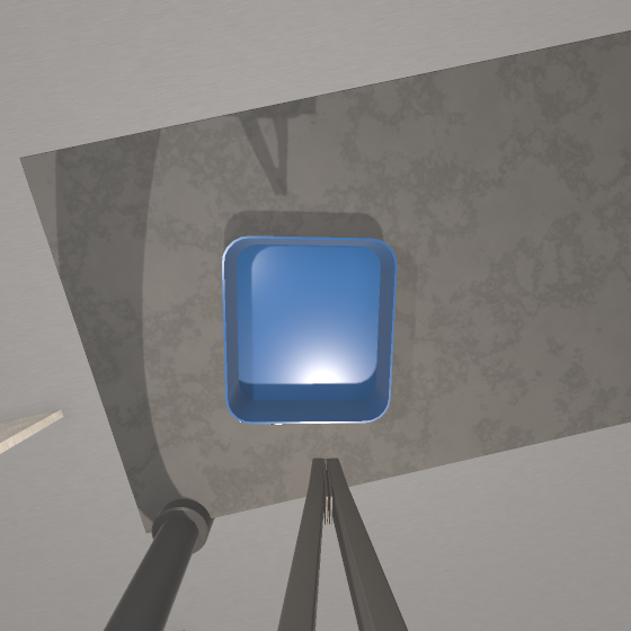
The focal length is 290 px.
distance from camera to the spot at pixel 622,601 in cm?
It's roughly 159 cm from the lens.
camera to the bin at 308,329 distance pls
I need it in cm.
Roughly 45.3 cm.
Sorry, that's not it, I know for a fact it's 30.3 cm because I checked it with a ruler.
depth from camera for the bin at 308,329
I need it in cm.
30.3 cm from the camera.
